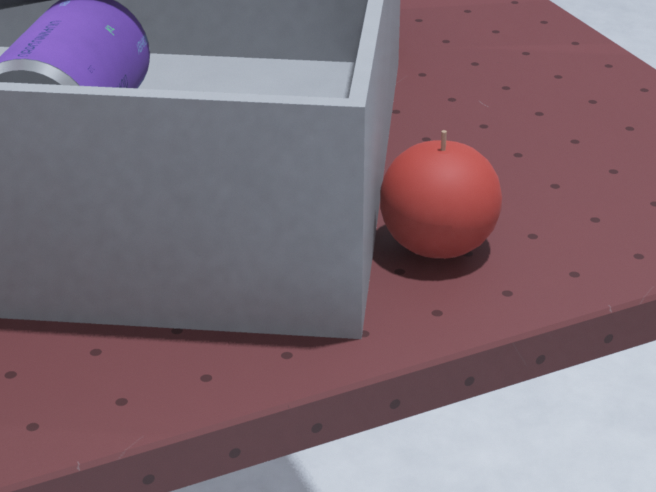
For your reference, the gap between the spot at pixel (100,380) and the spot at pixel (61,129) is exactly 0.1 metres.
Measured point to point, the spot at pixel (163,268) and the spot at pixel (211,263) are 0.02 metres apart.
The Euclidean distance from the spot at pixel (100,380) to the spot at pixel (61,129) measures 0.1 metres.
